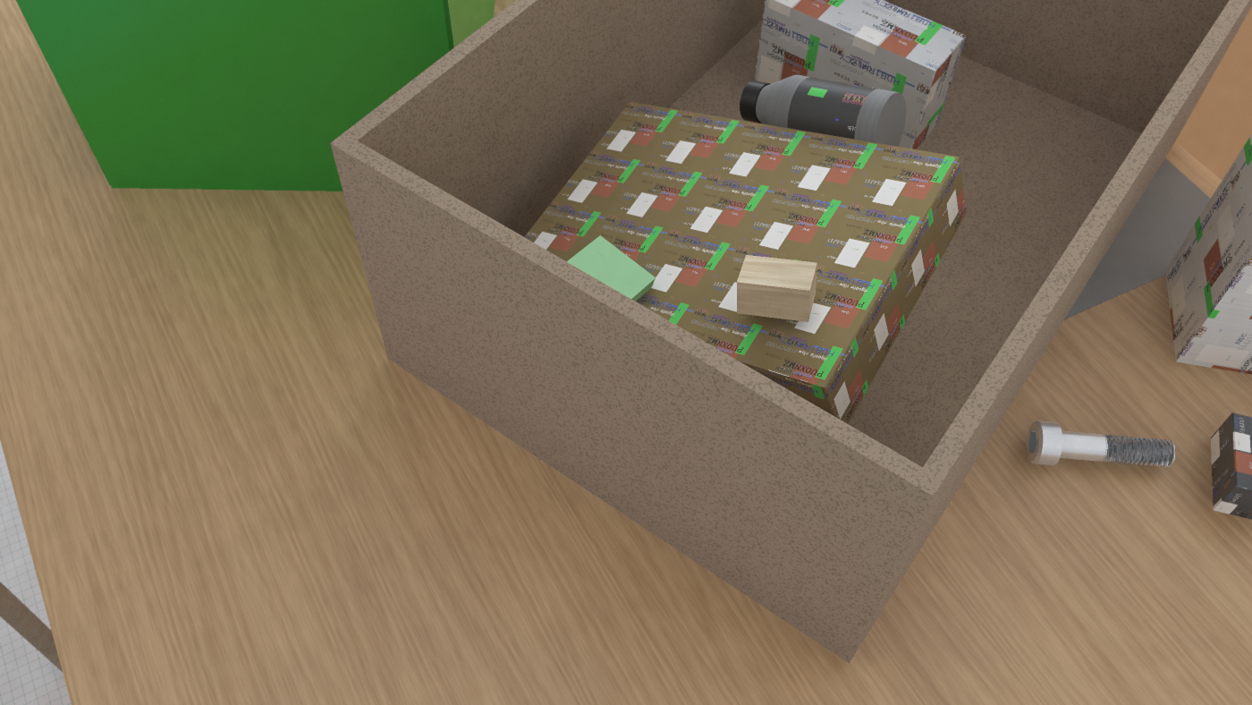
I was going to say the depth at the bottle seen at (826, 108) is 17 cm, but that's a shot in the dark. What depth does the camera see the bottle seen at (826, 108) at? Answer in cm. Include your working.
Actual size ≈ 3.8 cm
Opposite edges: (819, 132), (827, 80)
Apparent size = √((827 − 819)² + (132 − 80)²) = 53 px
Focal length ≈ 1100 px
Depth = focal length × actual size / apparent size = 1100 × 3.8 / 53 = 78.9 cm
